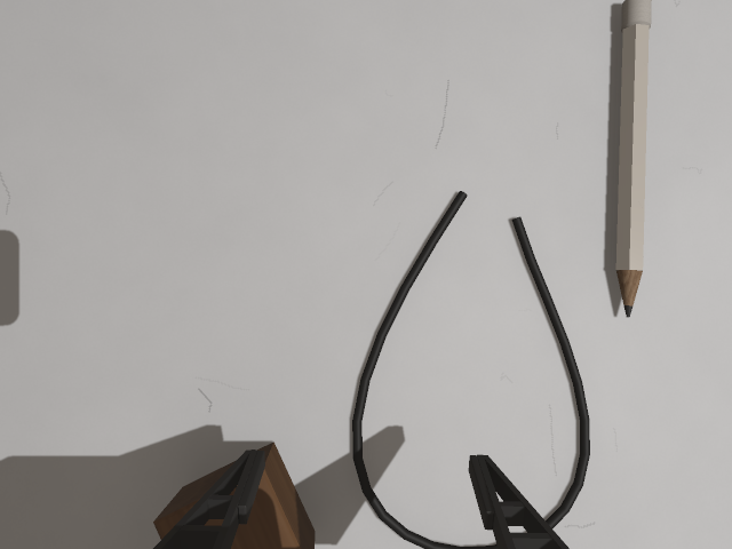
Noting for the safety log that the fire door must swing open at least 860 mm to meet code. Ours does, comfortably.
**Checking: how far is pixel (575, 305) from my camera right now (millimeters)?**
217

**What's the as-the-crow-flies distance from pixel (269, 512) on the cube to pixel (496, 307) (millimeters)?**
112

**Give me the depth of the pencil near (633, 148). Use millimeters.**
214

